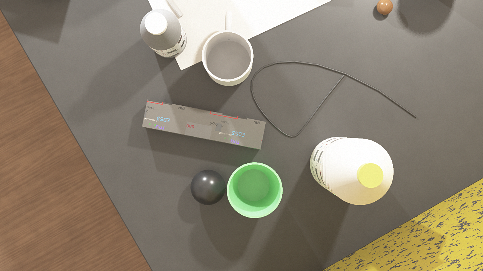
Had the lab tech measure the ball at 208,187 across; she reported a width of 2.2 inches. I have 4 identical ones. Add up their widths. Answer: 8.8 inches
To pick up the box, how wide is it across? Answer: 1.8 inches
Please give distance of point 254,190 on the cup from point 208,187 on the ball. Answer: 3.6 inches
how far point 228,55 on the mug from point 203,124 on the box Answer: 5 inches
